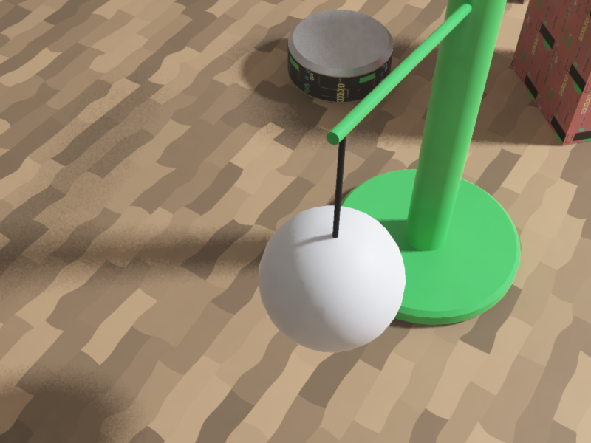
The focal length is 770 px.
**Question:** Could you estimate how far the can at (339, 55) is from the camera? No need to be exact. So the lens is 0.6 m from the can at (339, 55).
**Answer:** 0.6 m

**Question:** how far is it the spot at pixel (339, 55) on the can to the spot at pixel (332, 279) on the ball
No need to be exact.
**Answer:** around 0.32 m

